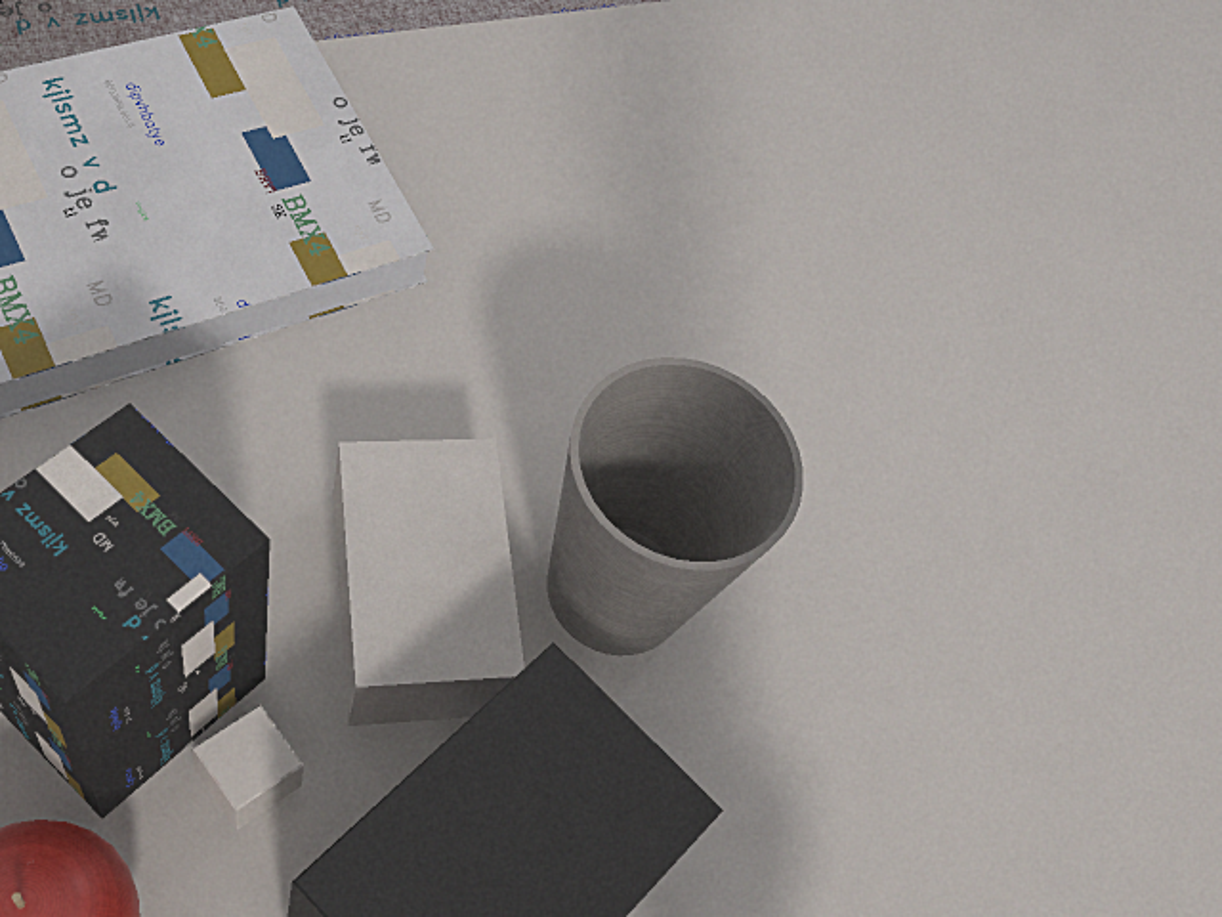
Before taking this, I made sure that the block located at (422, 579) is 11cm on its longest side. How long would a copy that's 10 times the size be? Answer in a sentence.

Going by the figure you gave, it's 110cm.

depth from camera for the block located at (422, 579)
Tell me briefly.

54.8cm from the camera.

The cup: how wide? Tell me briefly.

8.1cm wide.

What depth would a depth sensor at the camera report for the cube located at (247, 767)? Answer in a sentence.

The depth is 51.6cm.

